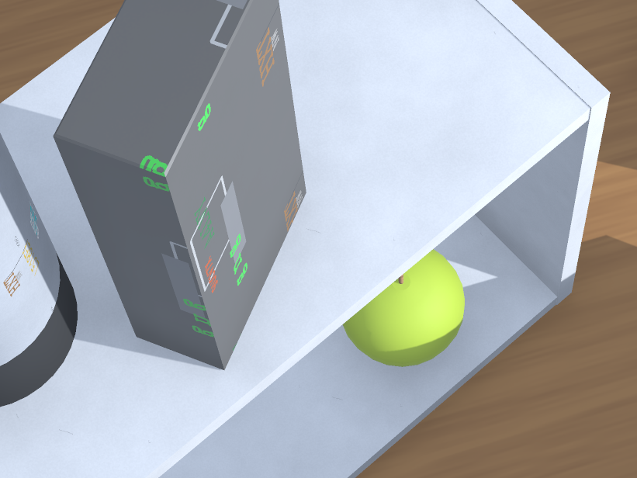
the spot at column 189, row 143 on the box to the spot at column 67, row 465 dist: 195mm.
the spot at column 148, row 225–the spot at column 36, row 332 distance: 106mm.
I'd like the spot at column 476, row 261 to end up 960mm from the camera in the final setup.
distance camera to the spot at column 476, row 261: 989mm.
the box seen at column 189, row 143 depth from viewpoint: 586mm.
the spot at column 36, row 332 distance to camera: 705mm.
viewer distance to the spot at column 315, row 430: 957mm.
